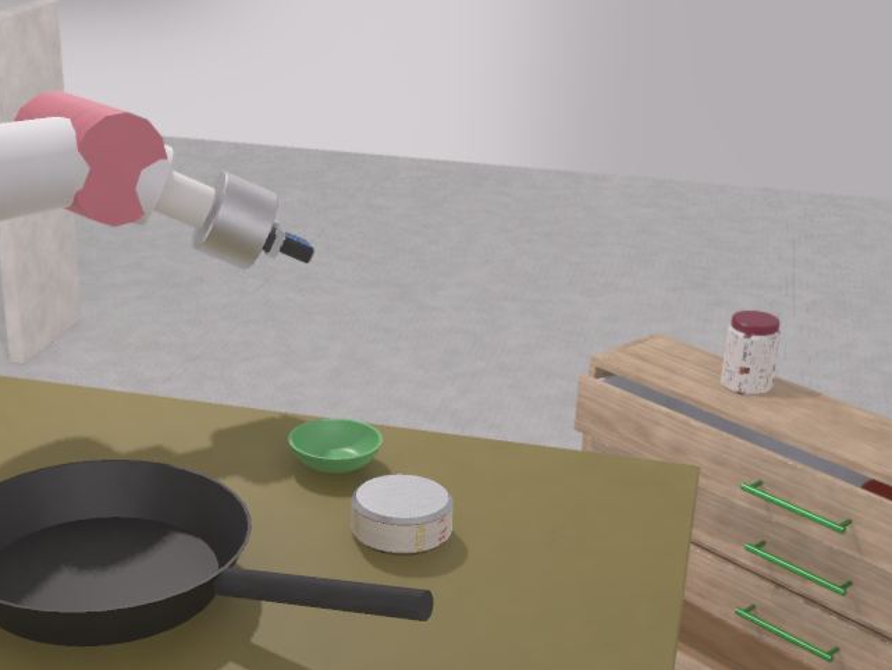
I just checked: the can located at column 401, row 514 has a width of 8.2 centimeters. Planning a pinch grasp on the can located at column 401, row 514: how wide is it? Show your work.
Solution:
Physical size = 8.2 cm (as stated)
No estimate is needed, so the answer is 8.2 cm.
